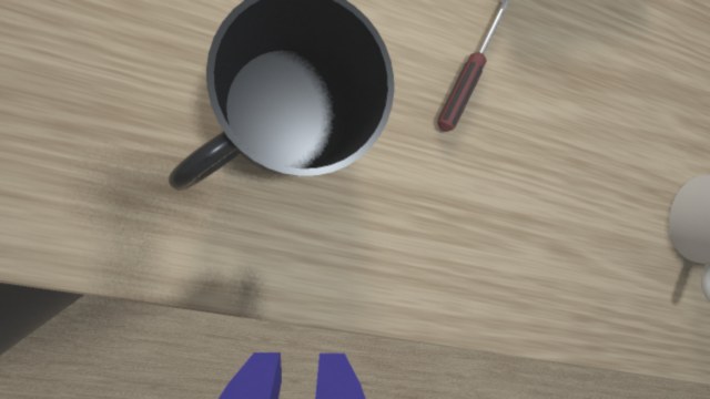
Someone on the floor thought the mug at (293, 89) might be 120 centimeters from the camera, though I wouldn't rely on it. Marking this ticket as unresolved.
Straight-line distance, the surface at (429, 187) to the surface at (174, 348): 84 centimeters.
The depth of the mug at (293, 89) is 26 centimeters.
